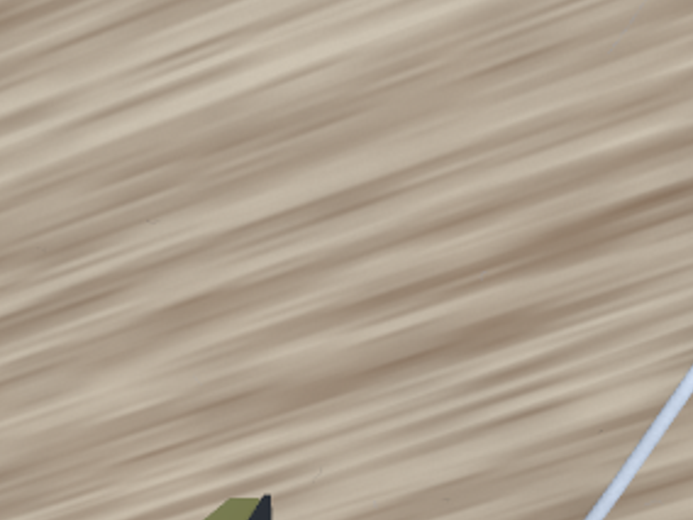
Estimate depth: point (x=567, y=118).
6.6 inches

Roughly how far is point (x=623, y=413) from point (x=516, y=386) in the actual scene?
1.1 inches

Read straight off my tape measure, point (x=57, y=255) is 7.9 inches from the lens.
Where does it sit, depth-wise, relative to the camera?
7.9 inches

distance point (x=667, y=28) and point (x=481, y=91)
1.8 inches

